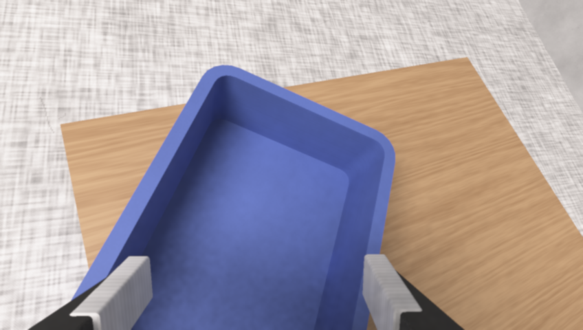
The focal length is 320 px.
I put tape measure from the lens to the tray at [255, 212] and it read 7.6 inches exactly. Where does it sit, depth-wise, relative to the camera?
7.6 inches
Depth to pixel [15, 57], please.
7.6 inches
